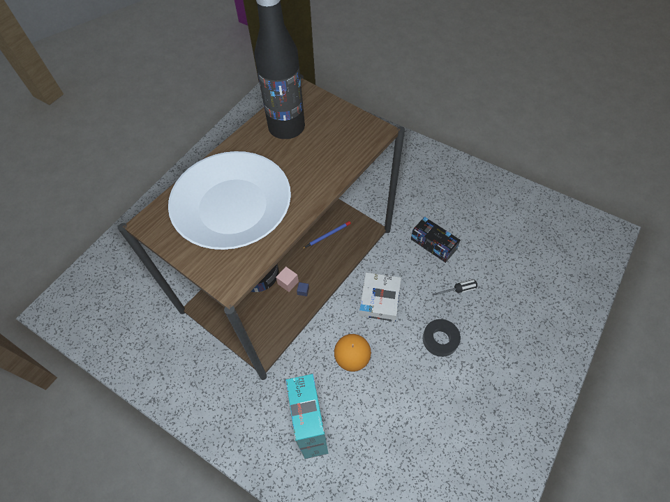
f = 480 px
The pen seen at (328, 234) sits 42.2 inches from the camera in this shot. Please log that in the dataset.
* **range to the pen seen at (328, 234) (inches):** 42.2
